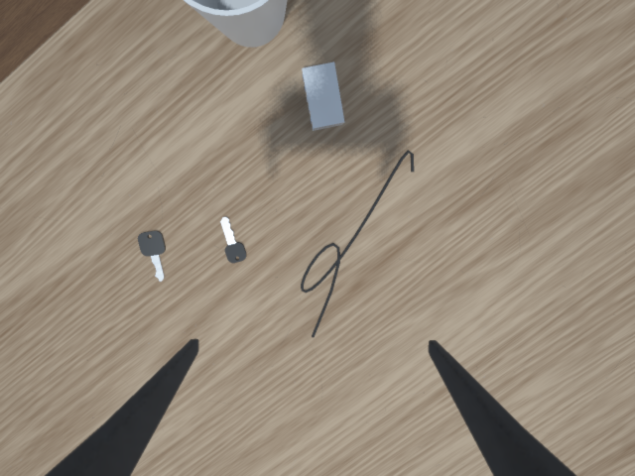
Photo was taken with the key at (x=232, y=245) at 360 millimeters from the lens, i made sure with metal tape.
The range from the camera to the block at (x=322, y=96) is 318 millimeters.
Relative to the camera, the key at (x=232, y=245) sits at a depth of 360 millimeters.
